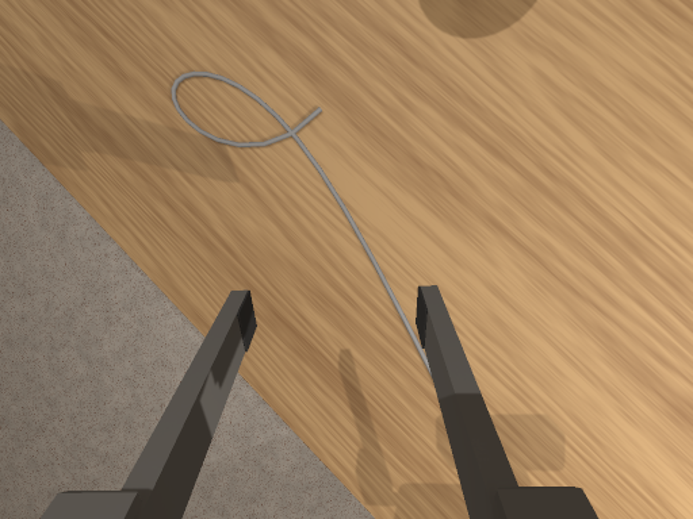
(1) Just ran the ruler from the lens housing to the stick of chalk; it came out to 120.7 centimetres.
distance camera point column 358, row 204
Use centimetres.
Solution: ~27.2 centimetres
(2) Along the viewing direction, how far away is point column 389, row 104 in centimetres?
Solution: ~25.7 centimetres
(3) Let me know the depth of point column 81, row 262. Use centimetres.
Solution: ~147.8 centimetres
